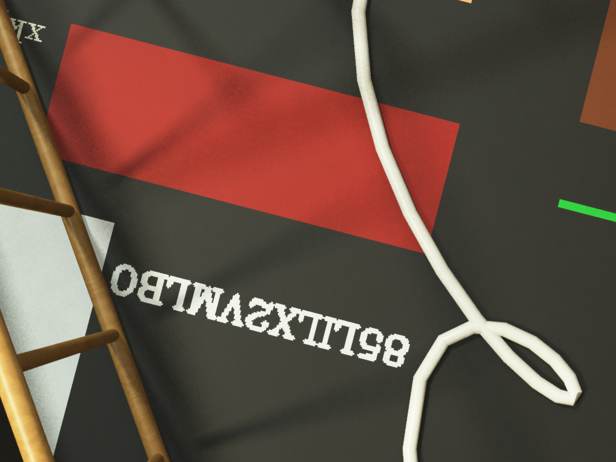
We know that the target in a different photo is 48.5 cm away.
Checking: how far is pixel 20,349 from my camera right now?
That's 56.8 cm.

